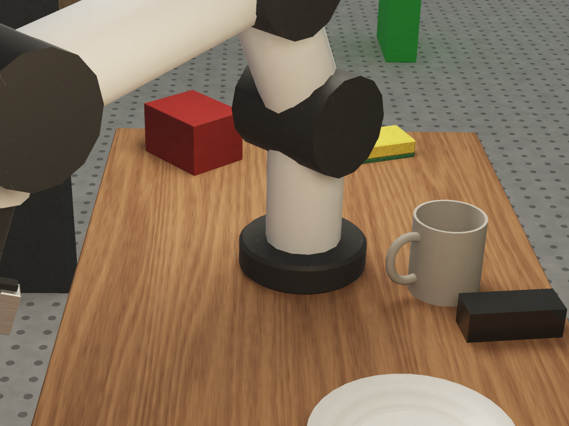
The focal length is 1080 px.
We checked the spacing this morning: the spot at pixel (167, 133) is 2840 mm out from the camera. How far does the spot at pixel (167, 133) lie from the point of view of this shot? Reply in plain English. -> The camera depth at the spot at pixel (167, 133) is 2840 mm.
